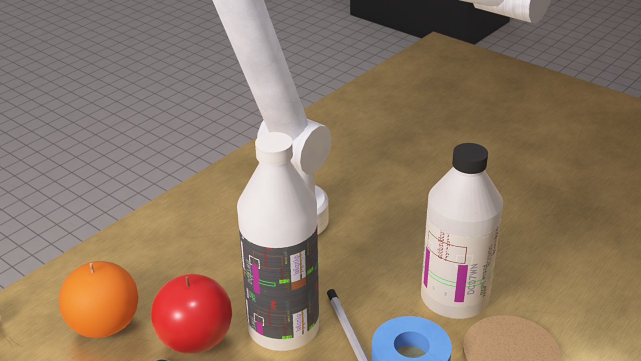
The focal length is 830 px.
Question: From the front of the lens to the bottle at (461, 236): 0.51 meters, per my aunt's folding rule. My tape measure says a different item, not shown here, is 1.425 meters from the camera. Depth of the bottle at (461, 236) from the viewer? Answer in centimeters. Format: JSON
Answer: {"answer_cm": 51}

